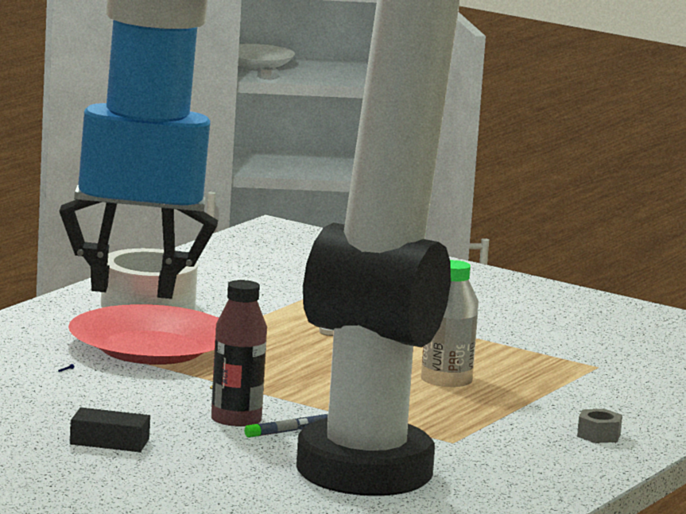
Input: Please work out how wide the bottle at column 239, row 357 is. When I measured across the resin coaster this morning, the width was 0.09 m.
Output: 0.05 m
